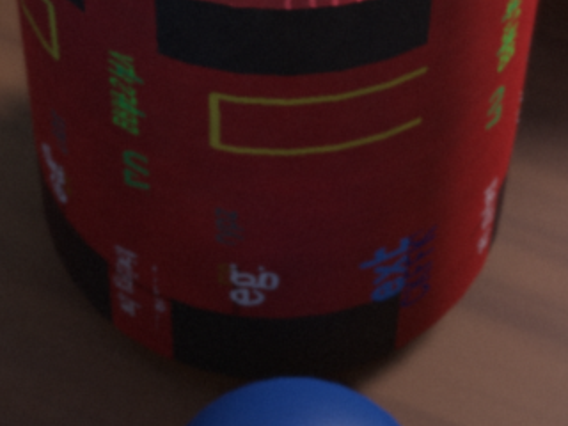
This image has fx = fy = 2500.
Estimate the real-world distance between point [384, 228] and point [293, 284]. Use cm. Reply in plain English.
The distance is about 1.6 cm.

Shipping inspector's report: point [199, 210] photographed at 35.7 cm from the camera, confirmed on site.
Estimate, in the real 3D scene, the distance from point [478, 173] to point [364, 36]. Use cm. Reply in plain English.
Straight line: 5.8 cm.

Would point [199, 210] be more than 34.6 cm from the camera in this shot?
Yep

